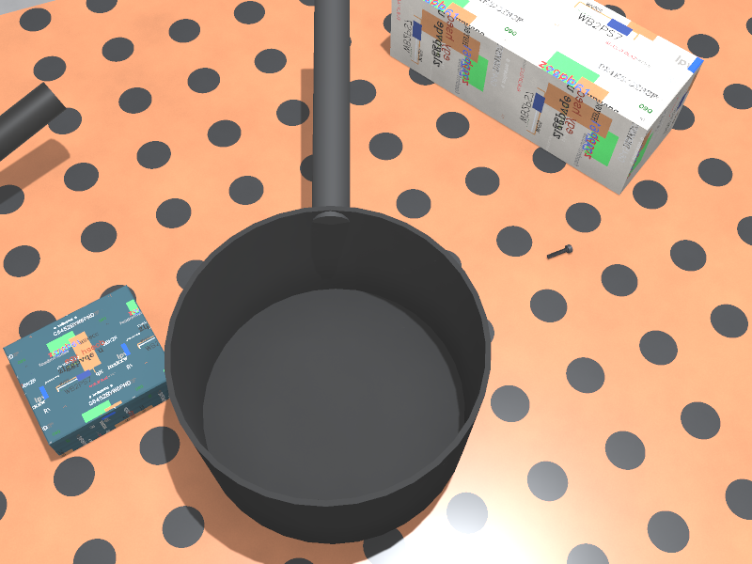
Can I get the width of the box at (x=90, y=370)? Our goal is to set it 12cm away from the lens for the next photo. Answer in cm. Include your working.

Depth ~ 55.0 cm
Opposite edges: (29, 404), (156, 339)
Span in the image = sqrt((156 - 29)**2 + (404 - 339)**2) = 143 px
Focal length ~ 930 px
Actual span = depth * span in the image / focal length = 55.0 * 143 / 930 = 8.5 cm
